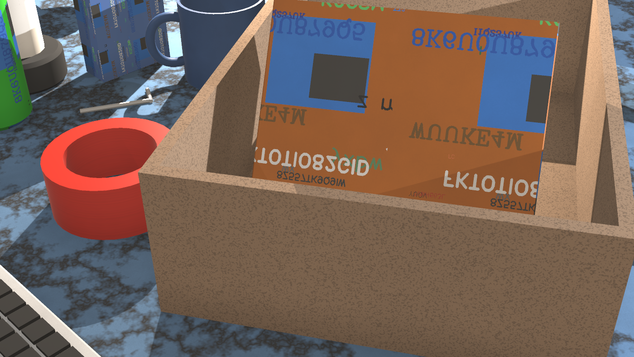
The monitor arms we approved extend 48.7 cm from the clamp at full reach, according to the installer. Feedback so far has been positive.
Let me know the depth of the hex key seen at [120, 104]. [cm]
Around 81.8 cm.
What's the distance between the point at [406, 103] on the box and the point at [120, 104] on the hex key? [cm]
Around 36.3 cm.
